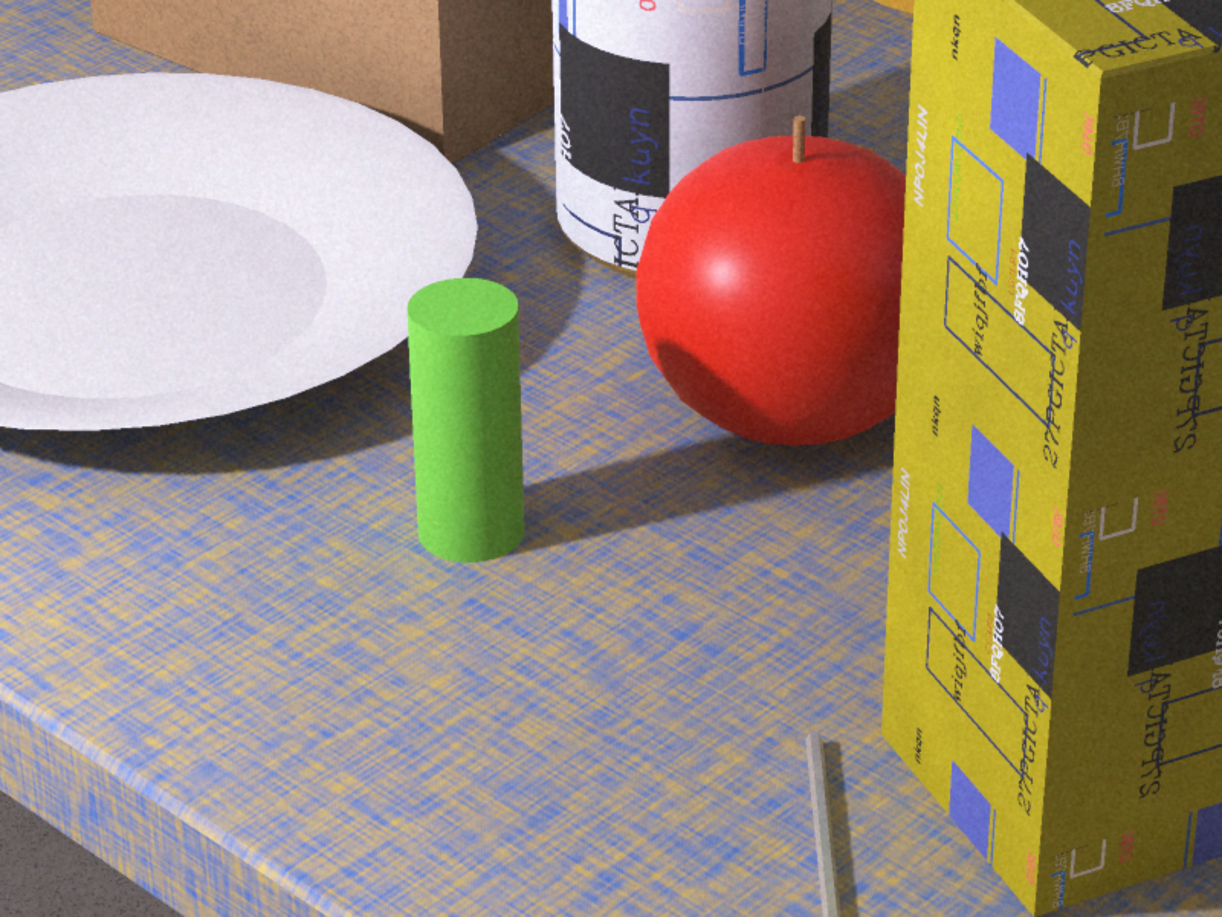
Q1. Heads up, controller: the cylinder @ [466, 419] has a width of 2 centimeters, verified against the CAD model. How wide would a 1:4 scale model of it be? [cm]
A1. 0.5 cm.

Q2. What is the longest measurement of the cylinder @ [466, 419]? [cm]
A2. 5.4 cm.

